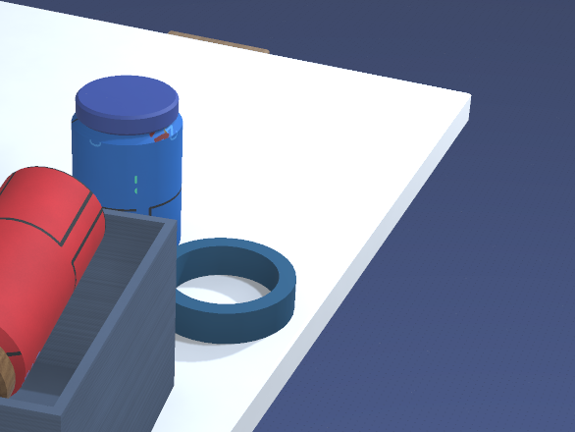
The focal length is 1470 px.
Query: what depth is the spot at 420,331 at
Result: approximately 253.2 centimeters
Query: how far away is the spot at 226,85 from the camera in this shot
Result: approximately 134 centimeters
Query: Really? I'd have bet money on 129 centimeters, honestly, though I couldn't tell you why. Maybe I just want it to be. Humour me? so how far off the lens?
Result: approximately 134 centimeters
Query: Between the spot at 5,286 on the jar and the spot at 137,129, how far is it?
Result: approximately 27.1 centimeters
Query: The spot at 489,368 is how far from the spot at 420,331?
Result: approximately 14.7 centimeters
